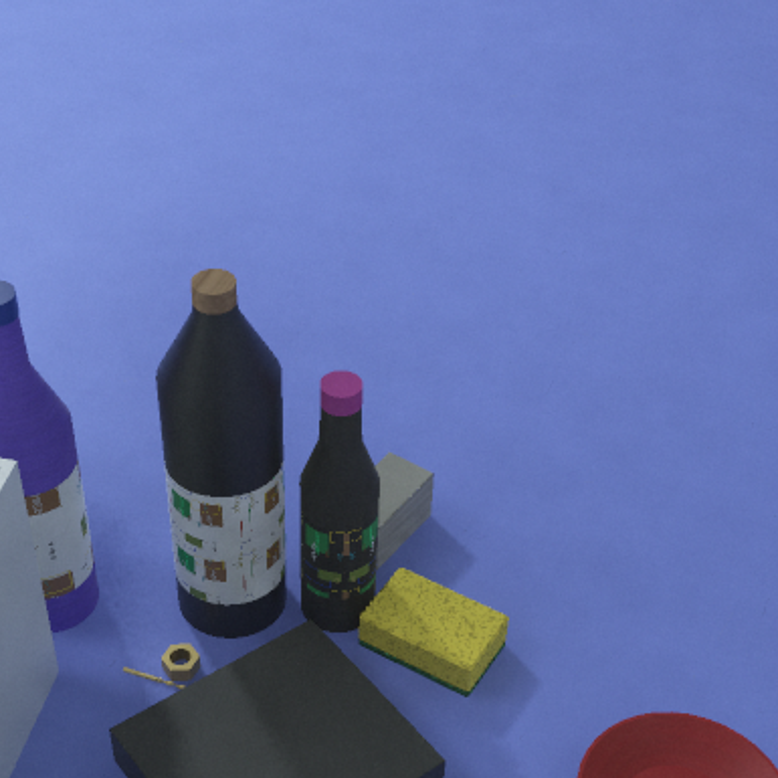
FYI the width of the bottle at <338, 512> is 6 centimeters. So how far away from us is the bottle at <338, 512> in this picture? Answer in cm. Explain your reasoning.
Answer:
True size = 6.0 cm (as stated)
Endpoints: (300, 501), (378, 501)
Apparent size = 378 - 300 = 78 px
Focal length ~ 1390 px
Distance from the camera = focal length * true size / apparent size = 1390 * 6.0 / 78 = 106.9 cm
